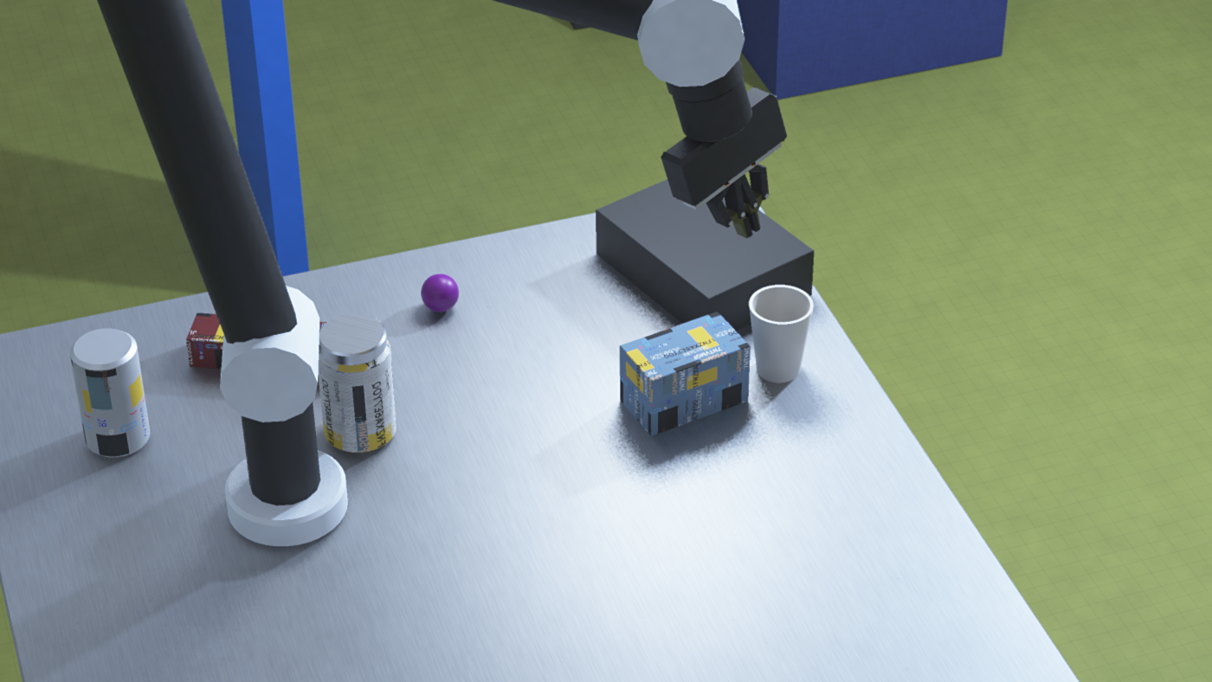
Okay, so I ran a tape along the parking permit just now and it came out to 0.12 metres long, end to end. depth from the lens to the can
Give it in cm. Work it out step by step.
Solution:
True span ≈ 13.3 cm
Edges: (100, 329), (119, 456)
Span in pixels = √((119 − 100)² + (456 − 329)²) = 128 px
Focal length ≈ 2560 px
Distance from the camera = focal length × true span ÷ span in pixels = 2560 × 13.3 ÷ 128 = 266.0 cm
